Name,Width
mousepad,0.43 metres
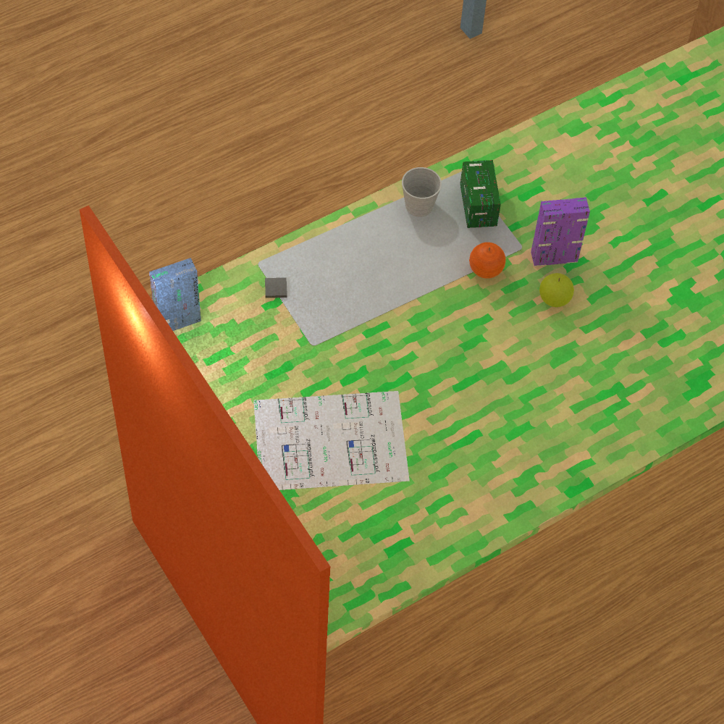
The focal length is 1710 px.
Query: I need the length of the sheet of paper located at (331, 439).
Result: 0.29 metres
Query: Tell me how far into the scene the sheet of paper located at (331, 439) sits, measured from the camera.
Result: 3.45 metres
